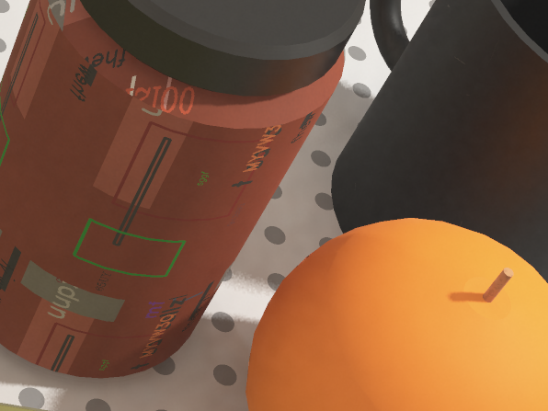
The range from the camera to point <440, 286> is 350 millimetres.
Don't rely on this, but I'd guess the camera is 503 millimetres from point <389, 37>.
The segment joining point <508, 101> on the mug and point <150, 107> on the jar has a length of 118 millimetres.
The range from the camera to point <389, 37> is 480 millimetres.
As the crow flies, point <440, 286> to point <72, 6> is 105 millimetres.
